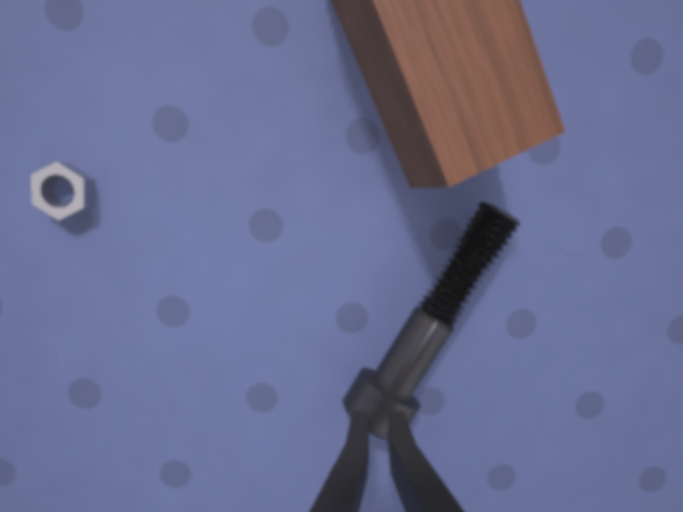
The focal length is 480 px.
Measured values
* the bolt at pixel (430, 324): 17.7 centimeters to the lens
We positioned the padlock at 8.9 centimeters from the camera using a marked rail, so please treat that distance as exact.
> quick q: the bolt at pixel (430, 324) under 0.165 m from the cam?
no
